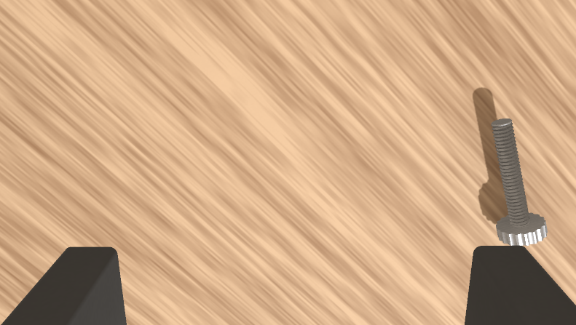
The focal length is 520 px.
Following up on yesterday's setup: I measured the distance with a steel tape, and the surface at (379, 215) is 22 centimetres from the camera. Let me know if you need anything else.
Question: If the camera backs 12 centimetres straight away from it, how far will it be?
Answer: 34 centimetres

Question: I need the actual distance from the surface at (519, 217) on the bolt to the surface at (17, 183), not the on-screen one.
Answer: 20.5 centimetres

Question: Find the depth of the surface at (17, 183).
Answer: 21.4 centimetres

